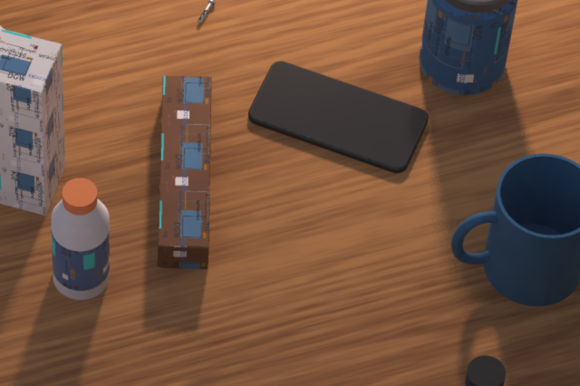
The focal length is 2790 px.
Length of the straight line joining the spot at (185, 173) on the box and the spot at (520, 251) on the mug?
About 1 foot.
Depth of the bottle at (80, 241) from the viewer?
I'd estimate 7.9 feet.
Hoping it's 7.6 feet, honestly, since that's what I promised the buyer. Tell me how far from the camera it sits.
Approximately 7.9 feet.
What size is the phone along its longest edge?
Roughly 0.5 feet.
